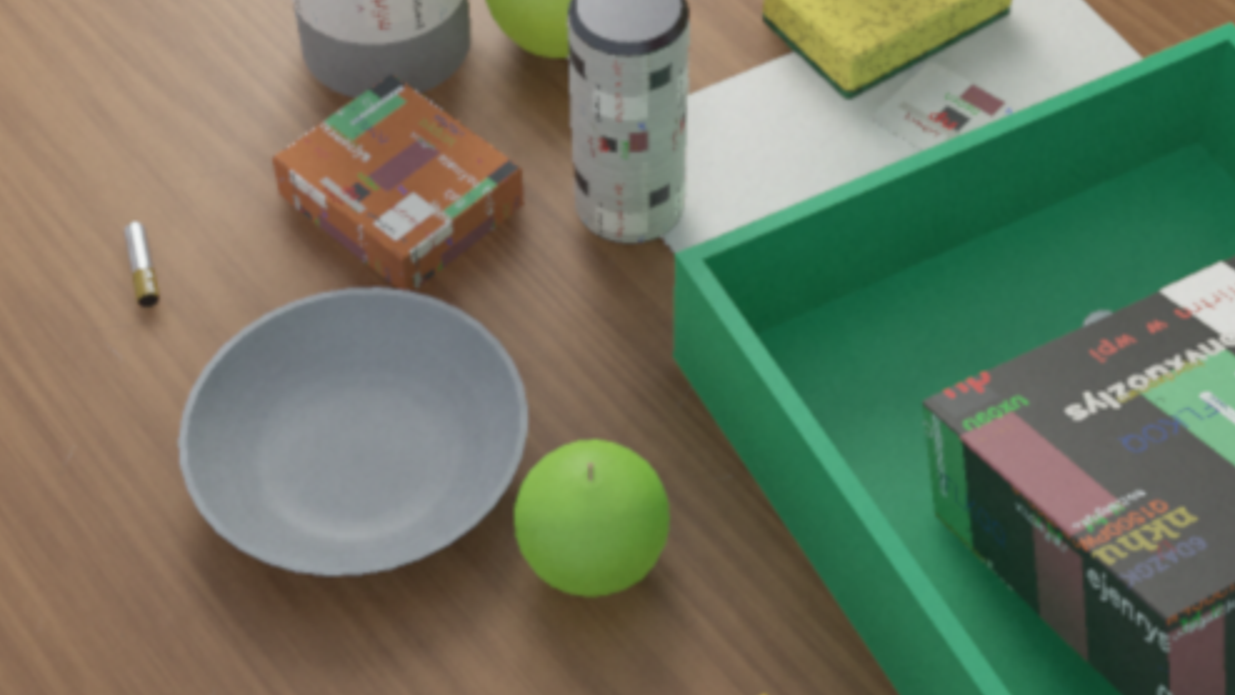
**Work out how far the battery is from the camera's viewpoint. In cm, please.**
96 cm.

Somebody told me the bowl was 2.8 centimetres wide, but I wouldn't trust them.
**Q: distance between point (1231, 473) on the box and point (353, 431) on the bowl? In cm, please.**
37.3 cm.

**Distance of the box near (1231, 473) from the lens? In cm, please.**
79 cm.

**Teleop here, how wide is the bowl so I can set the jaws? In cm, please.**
14.6 cm.

